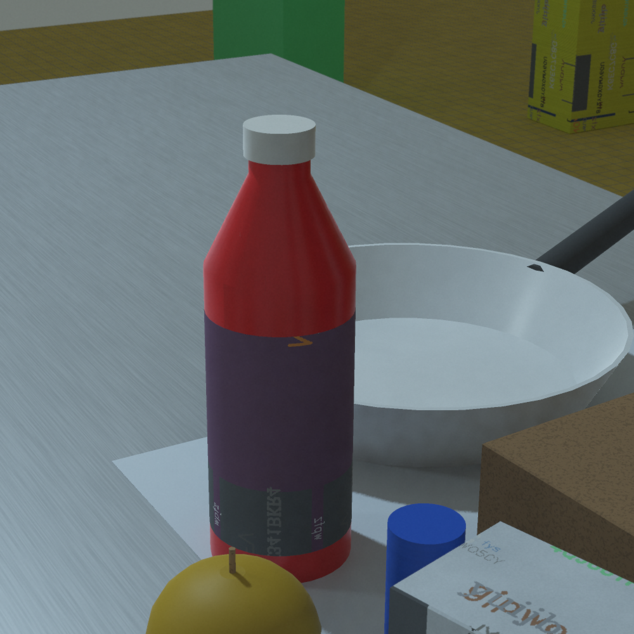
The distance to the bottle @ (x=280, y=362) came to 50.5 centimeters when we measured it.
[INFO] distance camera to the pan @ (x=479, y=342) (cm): 74.4
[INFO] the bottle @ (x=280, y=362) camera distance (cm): 50.5
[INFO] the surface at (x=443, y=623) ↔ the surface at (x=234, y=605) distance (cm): 7.5
